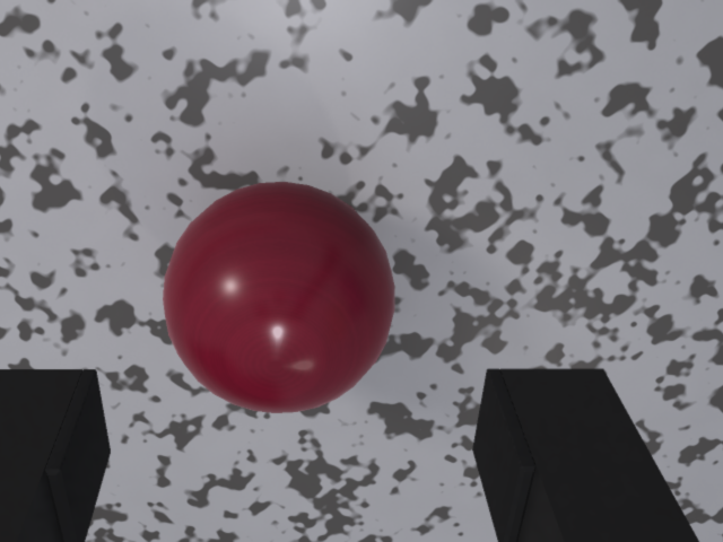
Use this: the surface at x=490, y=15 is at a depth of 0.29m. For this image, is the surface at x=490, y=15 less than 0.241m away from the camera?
nope
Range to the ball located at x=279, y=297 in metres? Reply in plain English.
It's 0.248m away.
